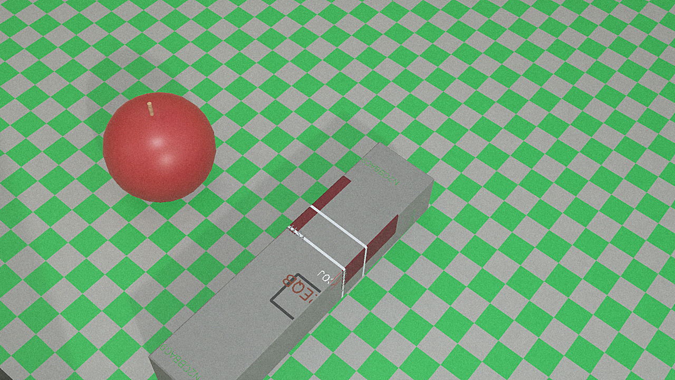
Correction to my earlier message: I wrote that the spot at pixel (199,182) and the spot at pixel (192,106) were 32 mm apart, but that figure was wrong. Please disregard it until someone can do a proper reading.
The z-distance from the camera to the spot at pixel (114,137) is 487 mm.
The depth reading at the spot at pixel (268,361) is 450 mm.
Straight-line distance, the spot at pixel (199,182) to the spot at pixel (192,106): 49 mm.
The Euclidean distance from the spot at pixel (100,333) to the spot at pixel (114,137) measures 120 mm.
